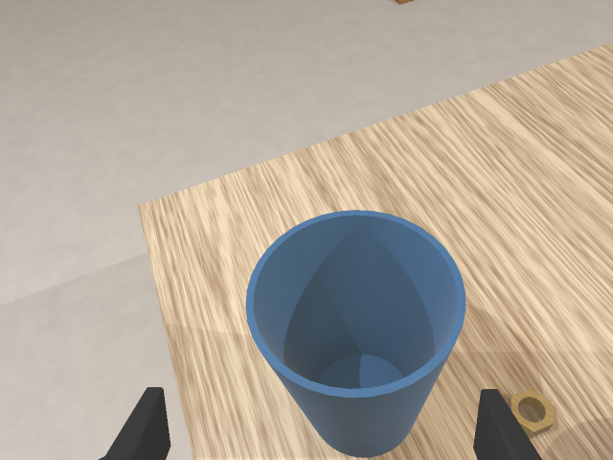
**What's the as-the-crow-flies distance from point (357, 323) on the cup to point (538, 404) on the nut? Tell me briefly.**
Just about 10 cm.

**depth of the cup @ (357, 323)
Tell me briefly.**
Estimated at 27.2 cm.

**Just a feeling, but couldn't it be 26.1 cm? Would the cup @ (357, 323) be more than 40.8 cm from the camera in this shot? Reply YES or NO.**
NO

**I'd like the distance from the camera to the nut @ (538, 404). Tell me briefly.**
I'd say 26.1 cm.

